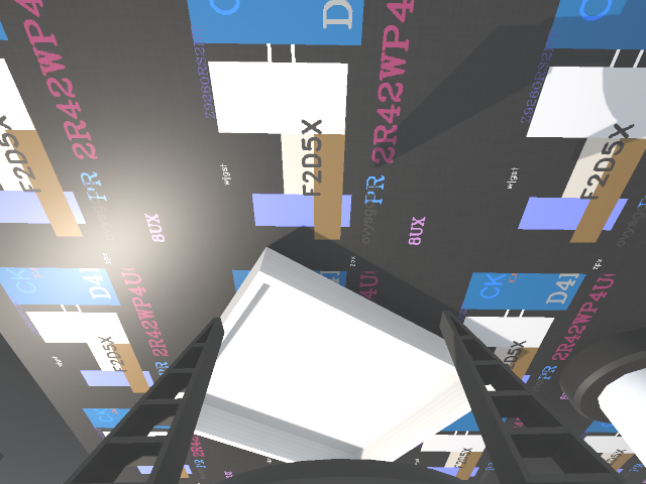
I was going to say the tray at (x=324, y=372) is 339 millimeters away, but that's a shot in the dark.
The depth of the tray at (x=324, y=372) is 251 millimeters.
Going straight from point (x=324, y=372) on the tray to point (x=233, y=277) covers 110 millimeters.
